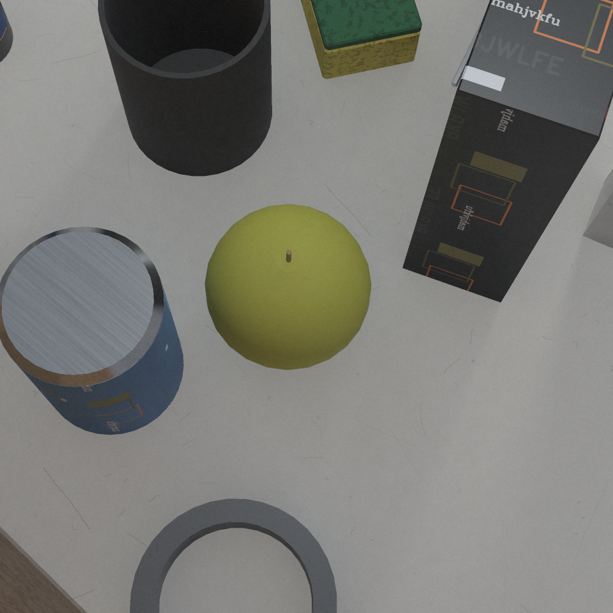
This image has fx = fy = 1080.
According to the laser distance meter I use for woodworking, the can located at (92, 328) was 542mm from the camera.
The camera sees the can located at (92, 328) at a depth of 542mm.
